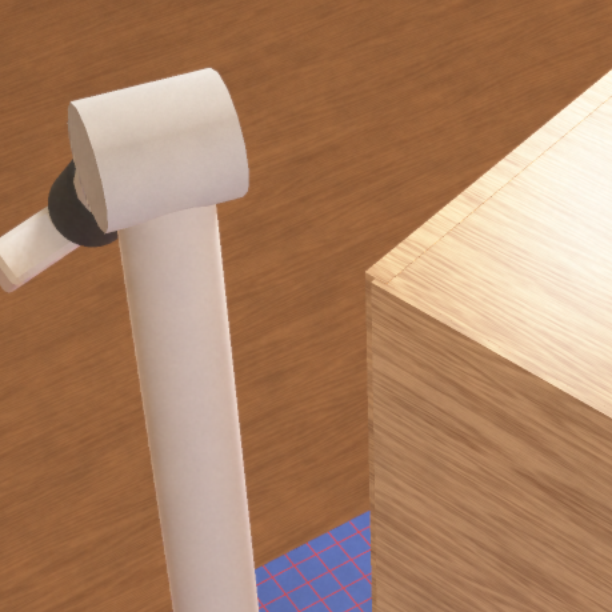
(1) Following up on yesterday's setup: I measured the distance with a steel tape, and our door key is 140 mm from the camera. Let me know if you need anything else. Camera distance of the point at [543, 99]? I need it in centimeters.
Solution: In camera coordinates, the point at [543, 99] has a depth of 321 centimetres.
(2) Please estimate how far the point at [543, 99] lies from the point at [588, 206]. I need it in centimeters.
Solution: A string stretched from the point at [543, 99] to the point at [588, 206] would measure 223.2 centimetres.
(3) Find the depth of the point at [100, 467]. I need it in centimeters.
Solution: The depth at the point at [100, 467] is 266.8 centimetres.
